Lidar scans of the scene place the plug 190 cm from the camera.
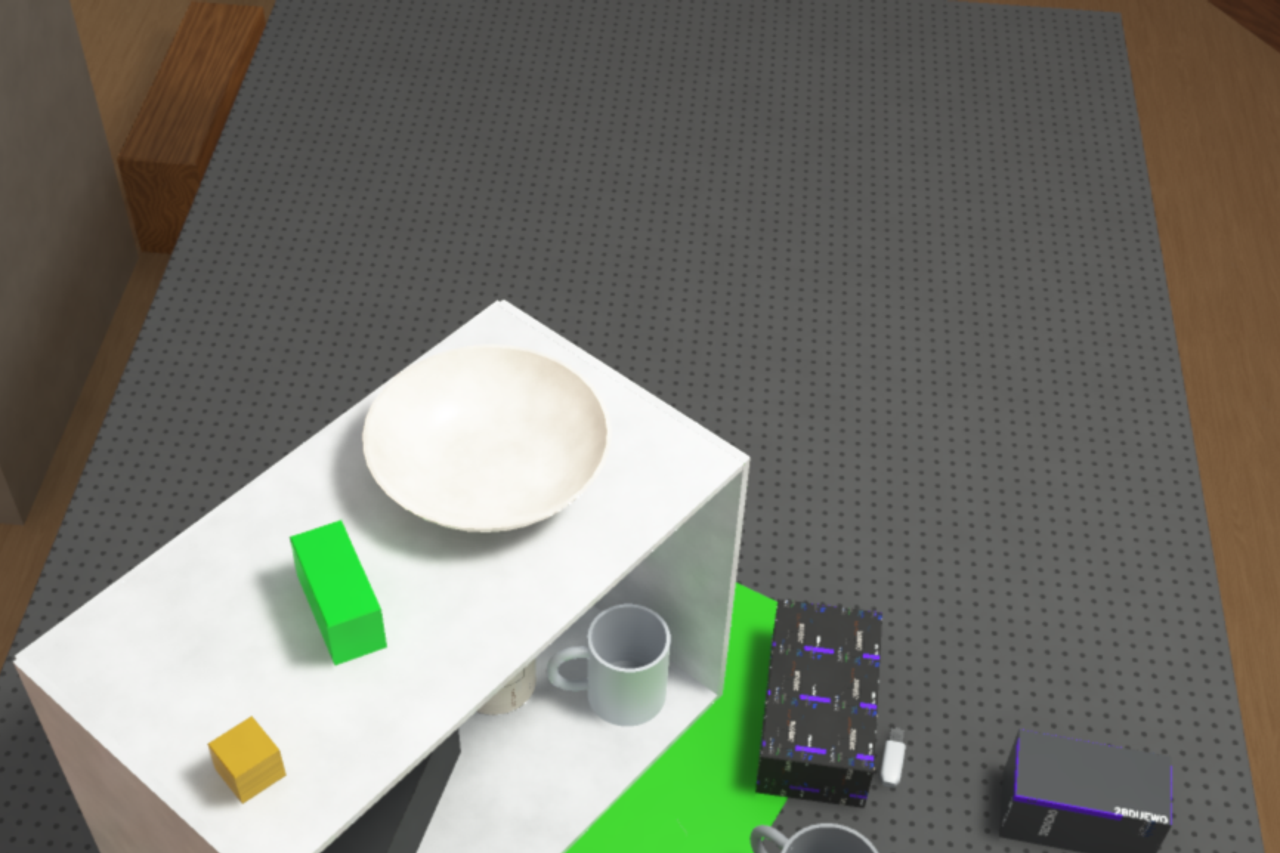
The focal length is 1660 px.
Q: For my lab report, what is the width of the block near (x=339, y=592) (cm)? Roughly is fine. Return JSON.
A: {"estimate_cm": 5}
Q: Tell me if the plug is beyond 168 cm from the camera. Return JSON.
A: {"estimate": true}
